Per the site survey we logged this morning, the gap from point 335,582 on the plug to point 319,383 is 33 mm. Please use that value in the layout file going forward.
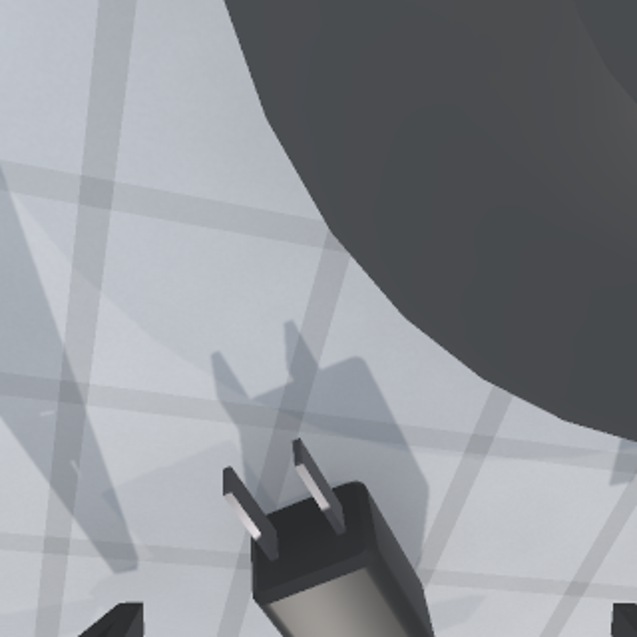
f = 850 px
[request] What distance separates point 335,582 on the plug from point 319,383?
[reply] It comes to 33 mm.
